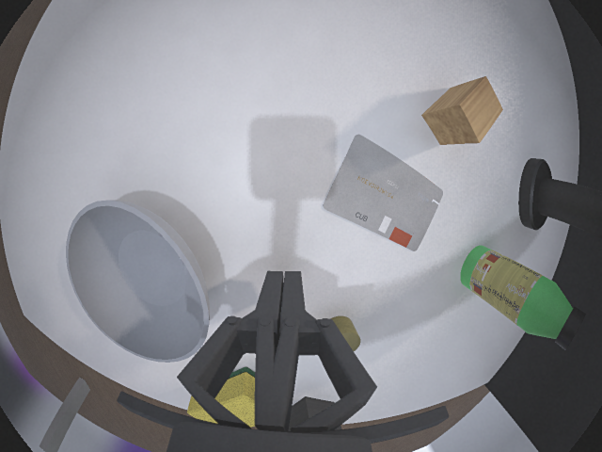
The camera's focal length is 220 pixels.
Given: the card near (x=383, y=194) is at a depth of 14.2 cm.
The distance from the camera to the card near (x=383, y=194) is 14.2 cm.
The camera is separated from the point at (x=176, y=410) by 115.7 cm.
